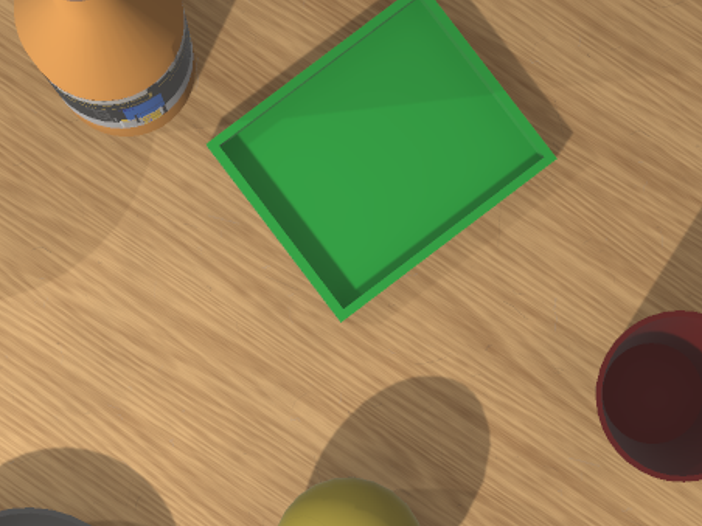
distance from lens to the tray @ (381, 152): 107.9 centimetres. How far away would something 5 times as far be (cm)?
539.5 centimetres

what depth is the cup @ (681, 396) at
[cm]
107.8 centimetres

